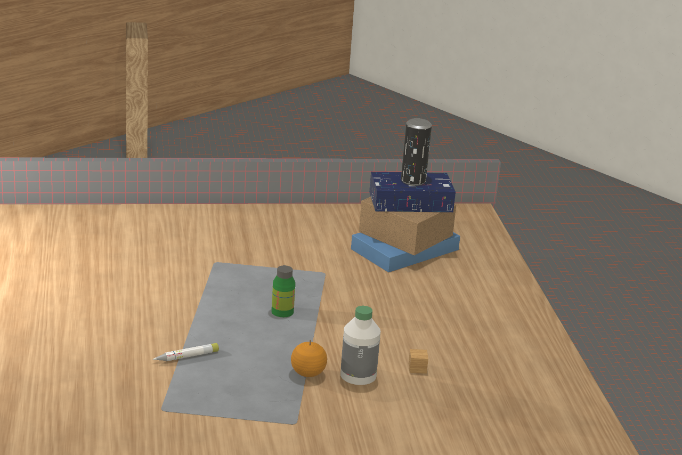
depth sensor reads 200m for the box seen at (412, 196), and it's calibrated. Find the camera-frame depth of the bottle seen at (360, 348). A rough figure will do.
~2.3m
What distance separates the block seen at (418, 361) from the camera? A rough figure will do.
~2.4m
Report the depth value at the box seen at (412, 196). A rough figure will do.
I think there's been a mix-up: it looks like 2.8m, not 200m.
